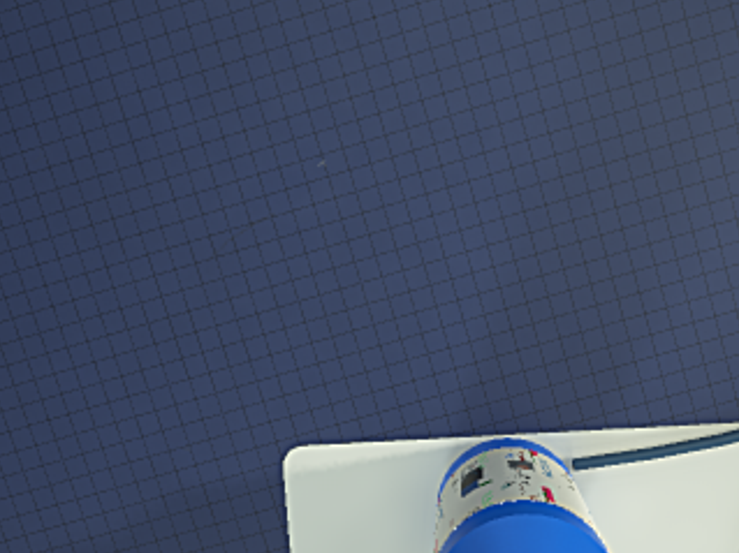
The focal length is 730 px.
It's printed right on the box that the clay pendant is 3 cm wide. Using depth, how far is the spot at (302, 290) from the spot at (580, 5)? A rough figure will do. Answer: My estimate is 16 cm.
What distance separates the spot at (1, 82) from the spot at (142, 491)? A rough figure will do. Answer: Estimated: 18 cm.
